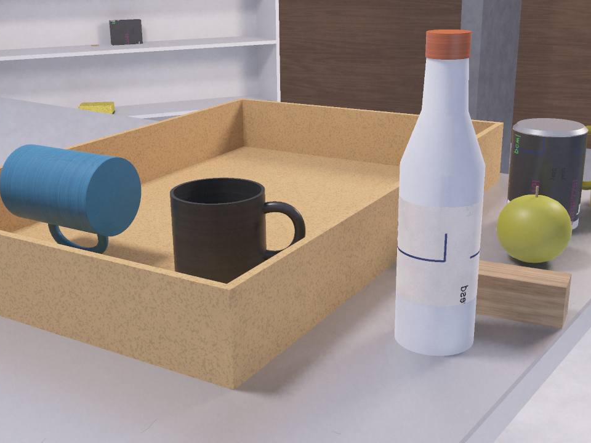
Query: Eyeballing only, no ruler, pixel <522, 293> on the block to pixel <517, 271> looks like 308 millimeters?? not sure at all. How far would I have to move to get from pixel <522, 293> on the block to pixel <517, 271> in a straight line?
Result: 24 millimeters
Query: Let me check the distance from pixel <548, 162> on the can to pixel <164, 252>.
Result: Around 395 millimeters.
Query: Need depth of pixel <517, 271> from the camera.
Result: Roughly 652 millimeters from the viewpoint.
